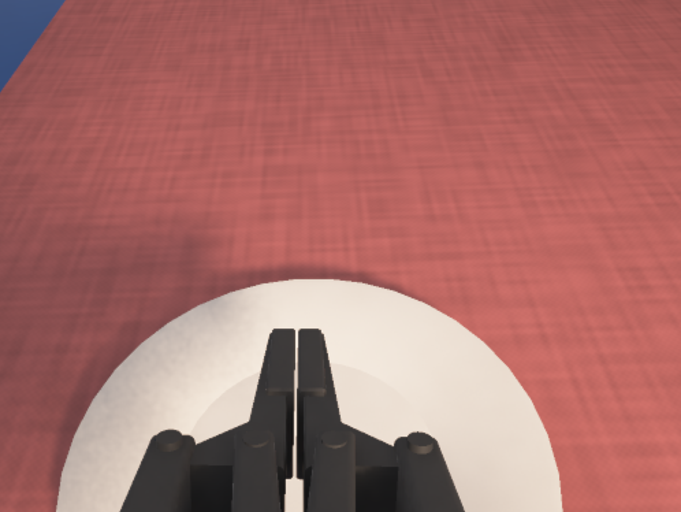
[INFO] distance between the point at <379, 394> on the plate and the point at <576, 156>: 0.199 metres
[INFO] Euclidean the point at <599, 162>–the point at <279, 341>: 0.267 metres
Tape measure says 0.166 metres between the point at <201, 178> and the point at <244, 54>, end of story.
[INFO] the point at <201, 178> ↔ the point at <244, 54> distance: 0.166 metres
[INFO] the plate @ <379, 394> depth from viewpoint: 0.261 metres
